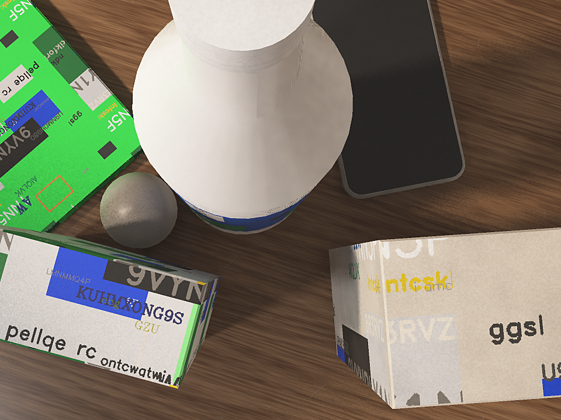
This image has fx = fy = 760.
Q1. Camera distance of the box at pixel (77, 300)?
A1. The z-distance from the camera to the box at pixel (77, 300) is 26.3 centimetres.

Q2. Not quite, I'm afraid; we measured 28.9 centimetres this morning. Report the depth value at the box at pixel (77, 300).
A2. The box at pixel (77, 300) has a depth from the camera of 28.9 centimetres.

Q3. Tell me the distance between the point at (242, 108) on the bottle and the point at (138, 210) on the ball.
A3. Between the point at (242, 108) on the bottle and the point at (138, 210) on the ball, the distance is 23.6 centimetres.

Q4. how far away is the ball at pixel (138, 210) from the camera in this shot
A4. Along the camera's viewing axis, the ball at pixel (138, 210) is 43.9 centimetres out.

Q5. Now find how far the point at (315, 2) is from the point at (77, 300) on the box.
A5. The Euclidean distance from the point at (77, 300) on the box to the point at (315, 2) measures 28.3 centimetres.

